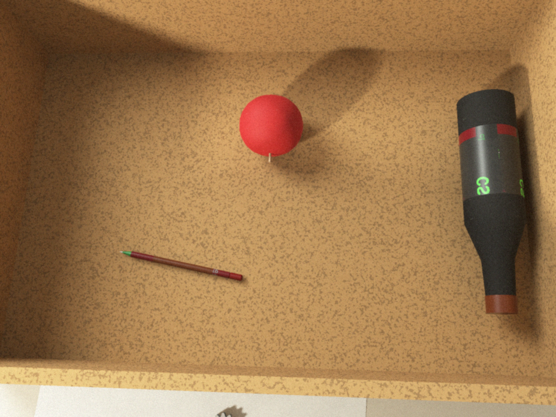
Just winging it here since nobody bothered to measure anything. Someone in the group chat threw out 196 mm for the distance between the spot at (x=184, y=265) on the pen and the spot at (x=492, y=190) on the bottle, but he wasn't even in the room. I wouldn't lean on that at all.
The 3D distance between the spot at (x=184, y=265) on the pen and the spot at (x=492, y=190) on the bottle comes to 334 mm.
